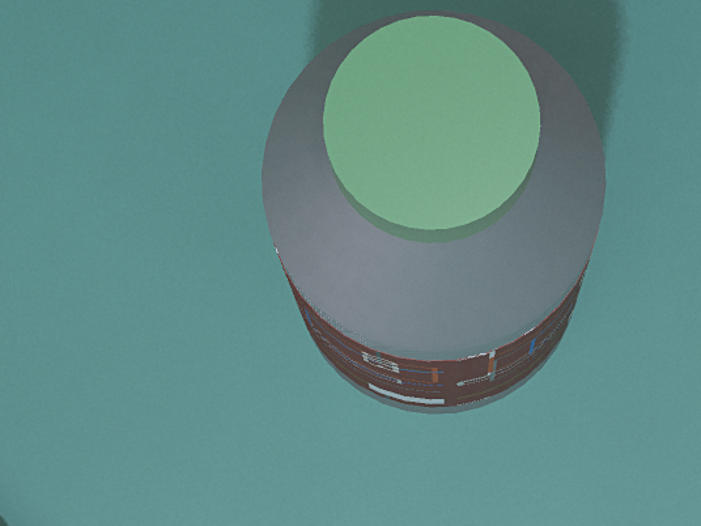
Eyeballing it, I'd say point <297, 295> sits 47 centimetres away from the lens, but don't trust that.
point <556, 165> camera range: 46 centimetres.
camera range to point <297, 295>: 51 centimetres.
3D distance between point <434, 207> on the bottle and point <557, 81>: 5 centimetres.
